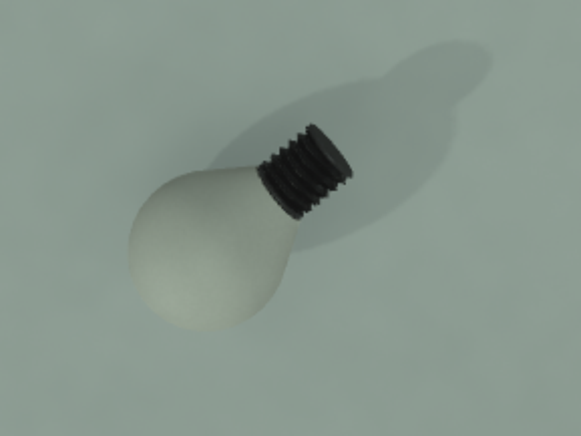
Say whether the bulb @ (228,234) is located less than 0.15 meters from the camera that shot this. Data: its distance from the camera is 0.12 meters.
Yes.
